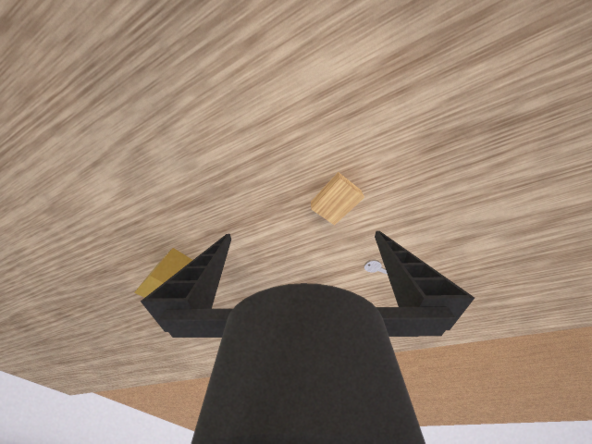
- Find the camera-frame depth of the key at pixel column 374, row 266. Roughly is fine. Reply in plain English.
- Roughly 12 inches.
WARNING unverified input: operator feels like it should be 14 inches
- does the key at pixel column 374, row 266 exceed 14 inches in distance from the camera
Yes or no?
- no
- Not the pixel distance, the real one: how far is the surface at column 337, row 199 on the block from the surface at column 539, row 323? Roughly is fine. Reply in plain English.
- Roughly 18 inches in a straight line.
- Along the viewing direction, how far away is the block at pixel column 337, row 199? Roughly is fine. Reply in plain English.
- 9 inches.
